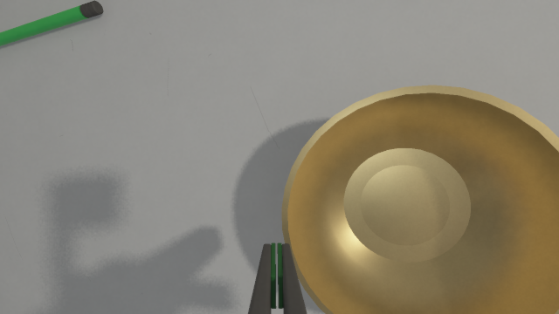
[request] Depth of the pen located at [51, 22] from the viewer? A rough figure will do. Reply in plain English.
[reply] 20 cm.
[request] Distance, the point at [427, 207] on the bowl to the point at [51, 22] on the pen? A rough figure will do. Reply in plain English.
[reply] Roughly 29 cm in a straight line.
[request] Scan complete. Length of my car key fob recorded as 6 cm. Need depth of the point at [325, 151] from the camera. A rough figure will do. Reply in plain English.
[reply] Roughly 14 cm.
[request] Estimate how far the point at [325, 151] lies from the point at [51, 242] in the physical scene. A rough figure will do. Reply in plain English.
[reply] I'd say 25 cm.
